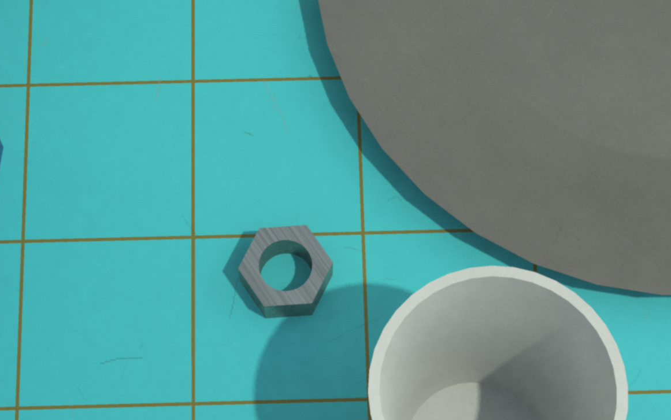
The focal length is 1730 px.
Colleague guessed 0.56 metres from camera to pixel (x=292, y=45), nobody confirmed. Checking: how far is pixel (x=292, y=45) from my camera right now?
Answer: Its depth is about 0.579 metres.
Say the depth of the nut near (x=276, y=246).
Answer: 0.546 metres from the camera.
